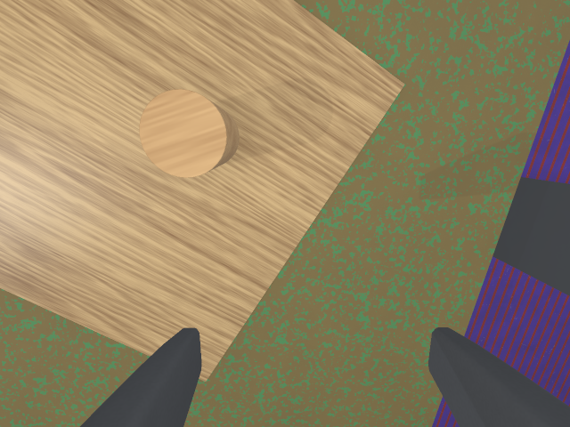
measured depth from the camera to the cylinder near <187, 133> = 15 centimeters
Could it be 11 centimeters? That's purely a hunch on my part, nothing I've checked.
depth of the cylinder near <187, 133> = 15 centimeters
